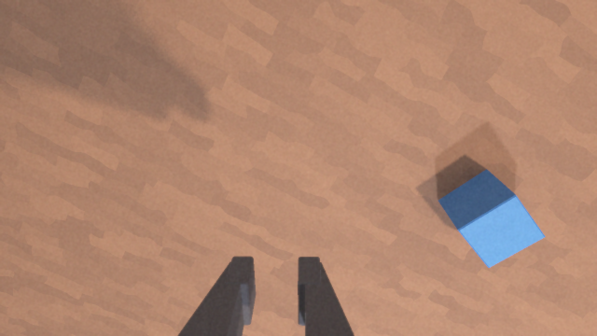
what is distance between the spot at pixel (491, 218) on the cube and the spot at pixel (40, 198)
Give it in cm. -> 31.6 cm or so.
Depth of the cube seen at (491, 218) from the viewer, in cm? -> About 20.8 cm from the camera.
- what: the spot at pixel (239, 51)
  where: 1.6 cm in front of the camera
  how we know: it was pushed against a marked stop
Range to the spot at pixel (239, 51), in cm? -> That 1.6 cm doesn't fit this picture. I'd estimate 21.2 cm.
